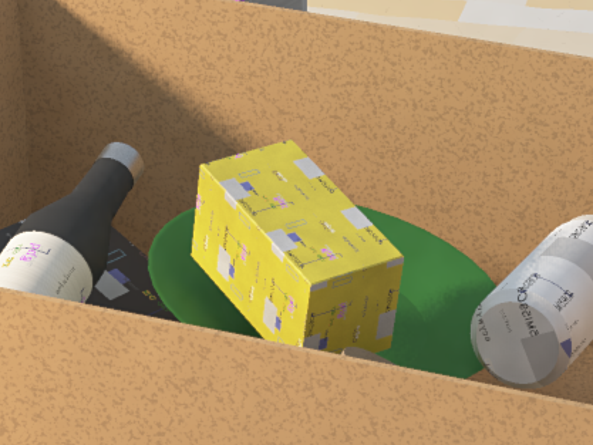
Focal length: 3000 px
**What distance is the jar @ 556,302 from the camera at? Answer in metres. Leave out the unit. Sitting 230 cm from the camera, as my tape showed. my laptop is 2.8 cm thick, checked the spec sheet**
2.3

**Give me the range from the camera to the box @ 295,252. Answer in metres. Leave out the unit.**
2.25

